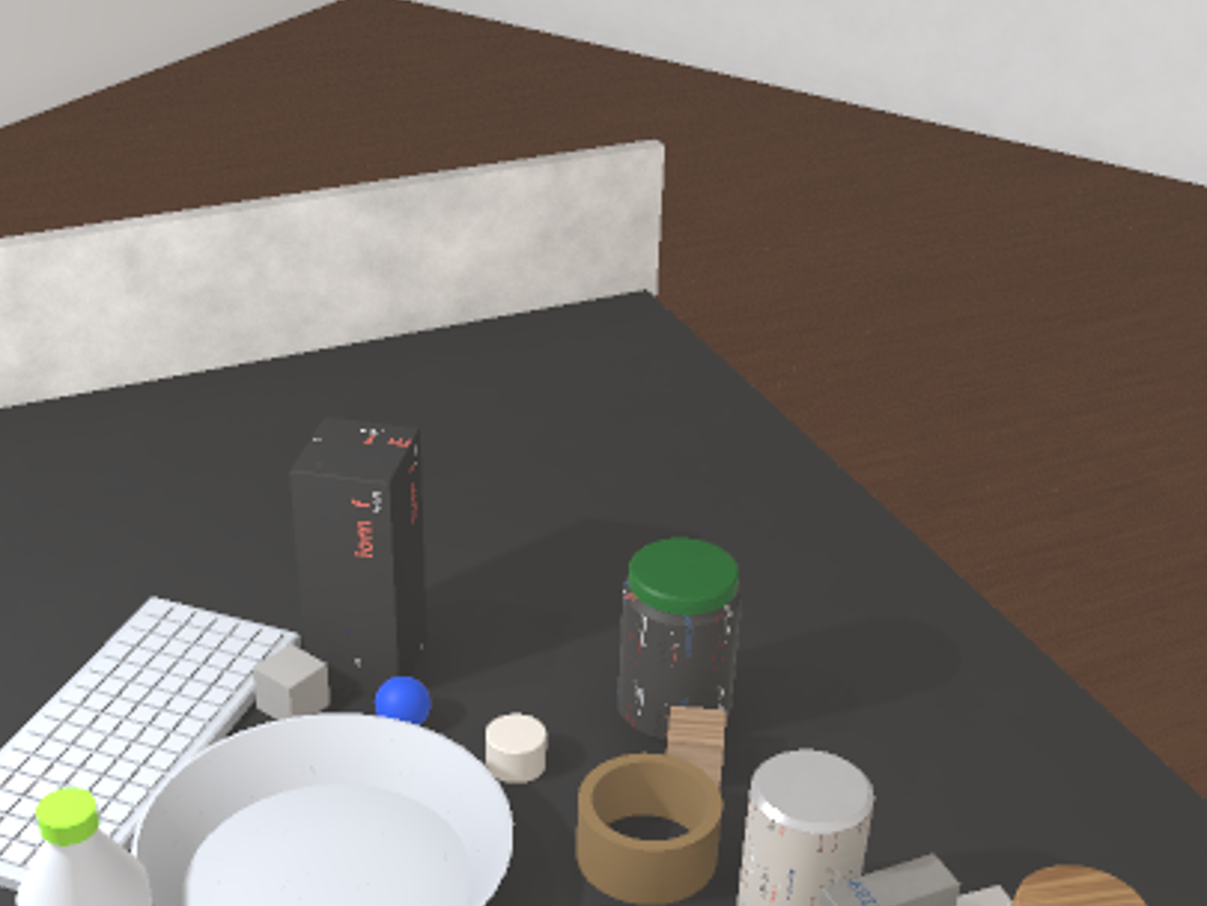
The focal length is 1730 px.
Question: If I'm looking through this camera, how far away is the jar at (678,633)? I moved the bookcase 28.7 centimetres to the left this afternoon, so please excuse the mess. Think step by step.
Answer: Real size ≈ 7.8 cm
Edges: (621, 635), (734, 642)
Size in pixels = √((734 − 621)² + (642 − 635)²) = 113 px
Depth = focal length × real size ÷ size in pixels = 1730 × 7.8 ÷ 113 = 119.4 cm
